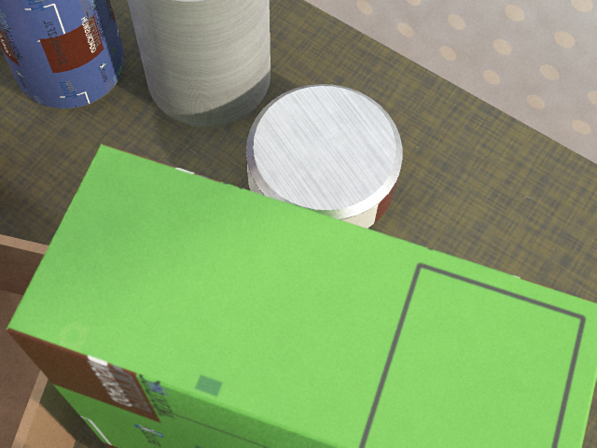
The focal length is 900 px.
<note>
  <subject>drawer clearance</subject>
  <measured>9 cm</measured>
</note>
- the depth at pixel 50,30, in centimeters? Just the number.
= 46.6
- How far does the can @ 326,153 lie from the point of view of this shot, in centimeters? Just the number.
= 48.6
